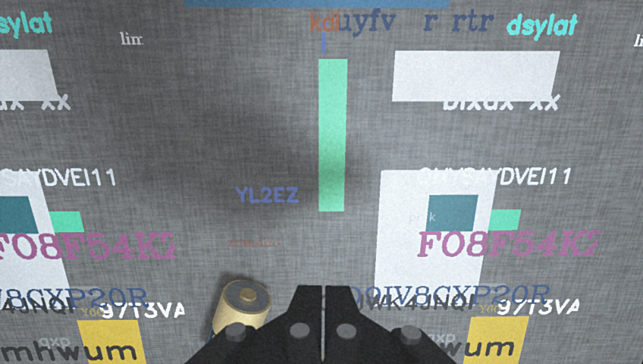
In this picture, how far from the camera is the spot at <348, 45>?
Approximately 140 mm.
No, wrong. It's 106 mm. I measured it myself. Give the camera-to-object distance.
The stated value is 106 mm.
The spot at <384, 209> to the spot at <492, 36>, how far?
71 mm
